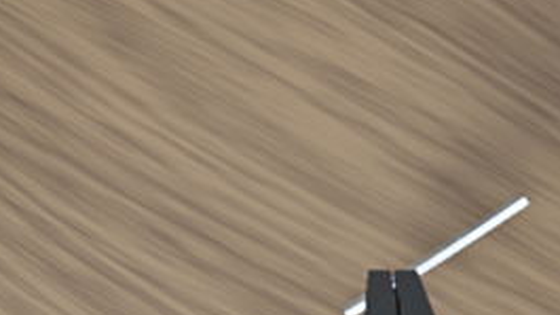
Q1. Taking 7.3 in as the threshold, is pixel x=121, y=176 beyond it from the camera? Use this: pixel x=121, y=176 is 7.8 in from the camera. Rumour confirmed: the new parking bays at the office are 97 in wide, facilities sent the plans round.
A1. yes

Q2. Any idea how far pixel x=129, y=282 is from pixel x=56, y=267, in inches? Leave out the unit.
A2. 1.3

